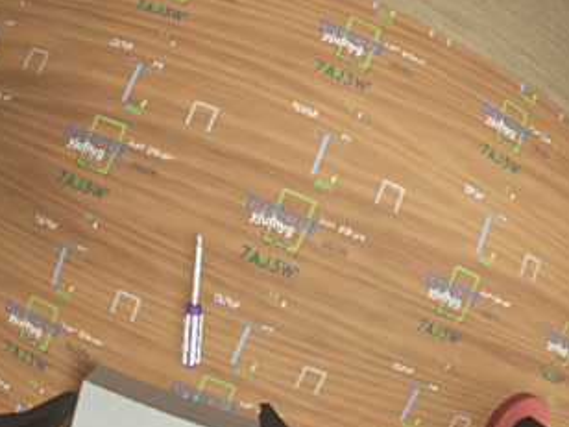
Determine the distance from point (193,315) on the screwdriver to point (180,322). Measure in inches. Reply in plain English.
Measured in 3D, the distance from point (193,315) on the screwdriver to point (180,322) is 0.9 in.

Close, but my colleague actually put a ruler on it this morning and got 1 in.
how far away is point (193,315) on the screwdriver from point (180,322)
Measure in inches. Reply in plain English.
As the crow flies, point (193,315) on the screwdriver to point (180,322) is 1 in.

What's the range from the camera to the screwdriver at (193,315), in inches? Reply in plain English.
The distance between the lens and the screwdriver at (193,315) is 14.5 in.

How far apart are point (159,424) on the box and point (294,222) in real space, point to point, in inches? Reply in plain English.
The straight-line distance between point (159,424) on the box and point (294,222) is 9.1 in.

